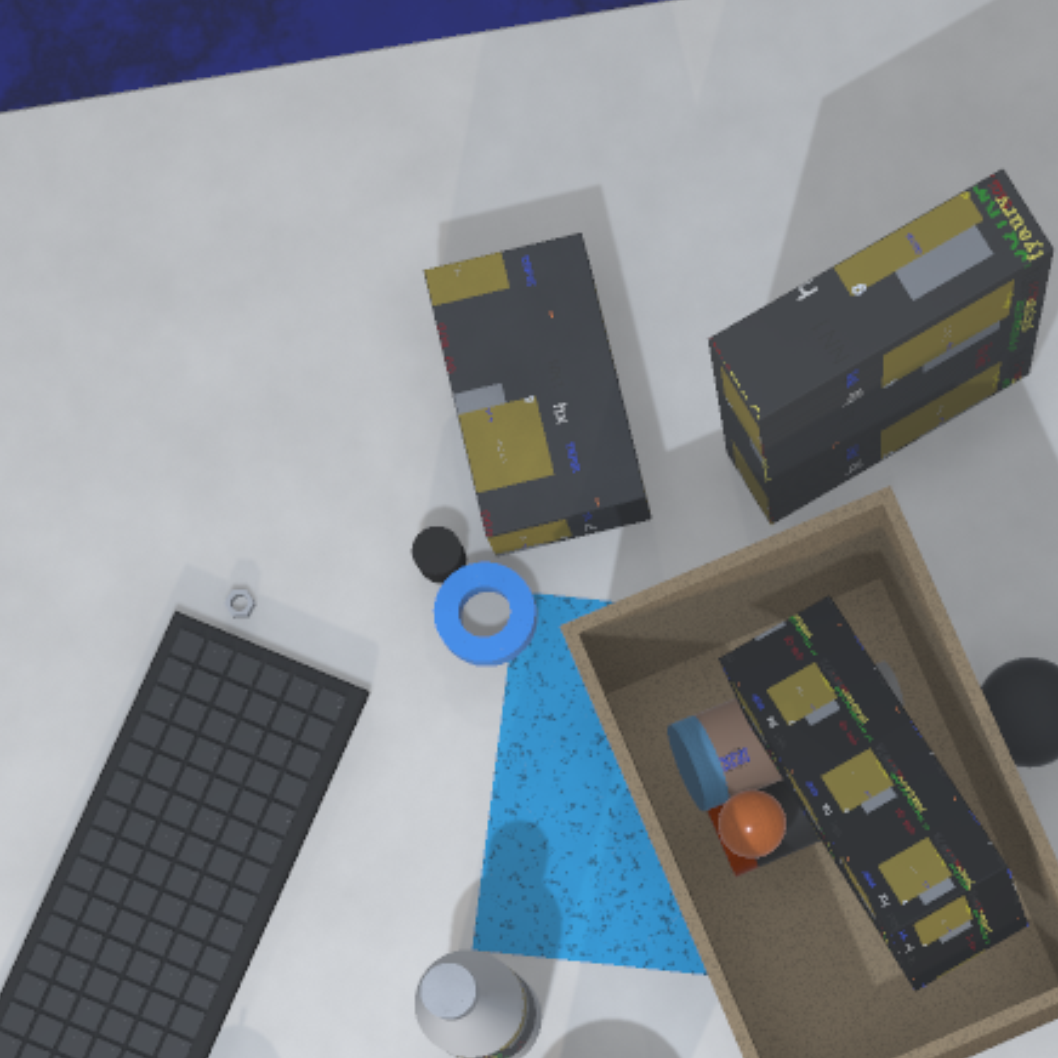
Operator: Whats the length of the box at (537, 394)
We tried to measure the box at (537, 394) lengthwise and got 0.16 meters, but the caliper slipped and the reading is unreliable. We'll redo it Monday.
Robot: 0.18 meters.
